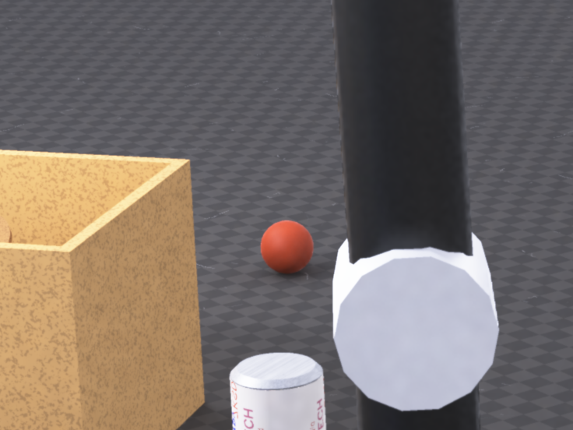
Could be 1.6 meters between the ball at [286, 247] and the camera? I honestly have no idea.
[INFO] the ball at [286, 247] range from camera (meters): 2.4
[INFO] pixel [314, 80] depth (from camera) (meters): 3
